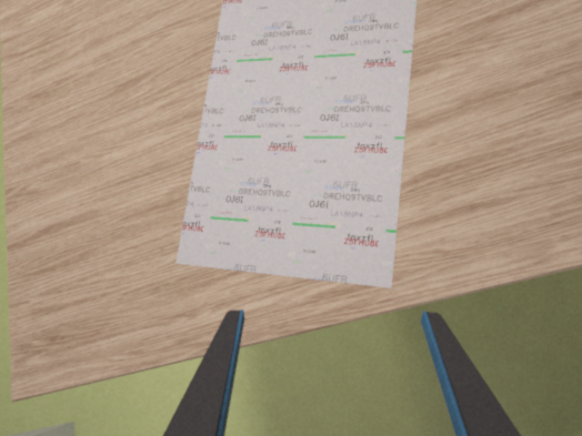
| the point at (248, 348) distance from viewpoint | 1240 mm. |
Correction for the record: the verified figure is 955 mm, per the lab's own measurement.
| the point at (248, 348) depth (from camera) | 955 mm. |
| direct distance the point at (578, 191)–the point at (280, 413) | 865 mm. |
